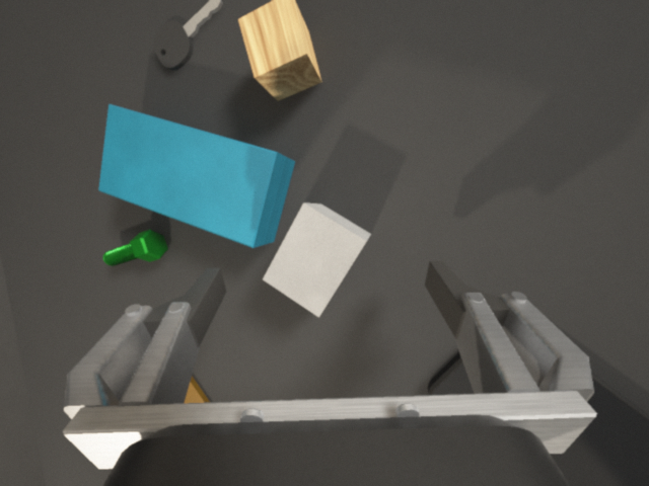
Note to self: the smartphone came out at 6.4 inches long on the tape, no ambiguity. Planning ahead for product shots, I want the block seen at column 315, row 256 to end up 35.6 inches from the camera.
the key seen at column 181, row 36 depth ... 6.3 inches
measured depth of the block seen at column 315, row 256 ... 5 inches
